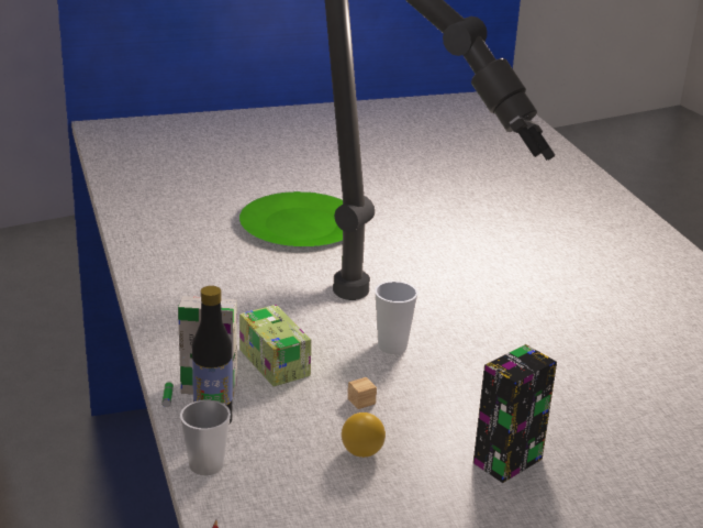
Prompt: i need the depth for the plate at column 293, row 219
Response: 7.9 feet.

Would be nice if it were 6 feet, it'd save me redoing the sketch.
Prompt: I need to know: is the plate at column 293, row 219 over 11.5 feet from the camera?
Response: No.

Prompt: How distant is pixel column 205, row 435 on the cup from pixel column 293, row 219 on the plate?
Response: 2.8 feet.

